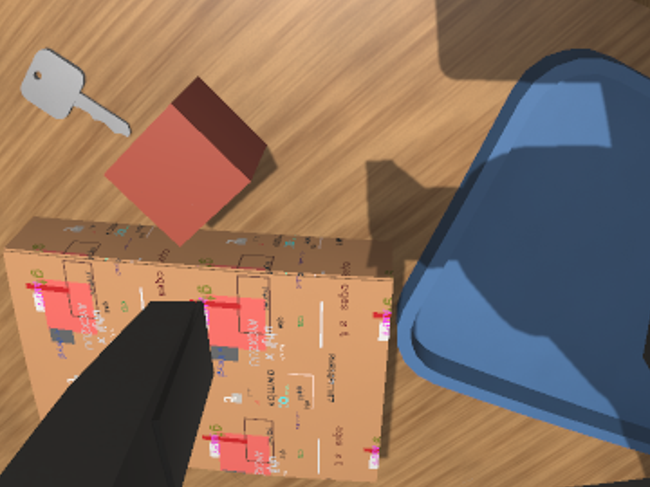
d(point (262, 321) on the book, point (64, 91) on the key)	13 cm
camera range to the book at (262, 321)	30 cm
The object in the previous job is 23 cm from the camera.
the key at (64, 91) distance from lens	29 cm
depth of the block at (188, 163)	26 cm
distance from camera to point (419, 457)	38 cm
